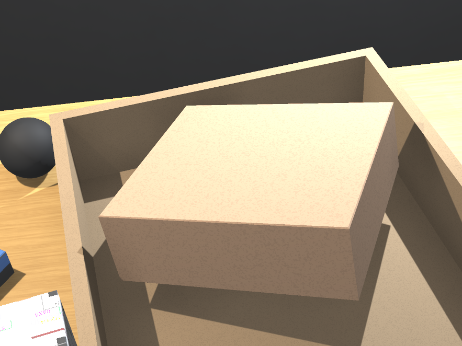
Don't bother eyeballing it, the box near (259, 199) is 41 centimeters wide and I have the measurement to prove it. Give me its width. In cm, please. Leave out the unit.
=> 41
